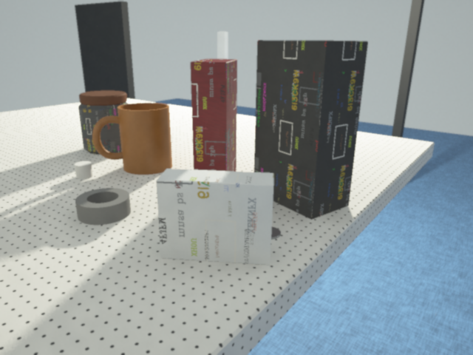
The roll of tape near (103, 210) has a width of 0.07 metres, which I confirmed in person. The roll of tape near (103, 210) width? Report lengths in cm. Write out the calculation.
Actual span = 7.0 cm (given)
So the width is 7.0 cm.
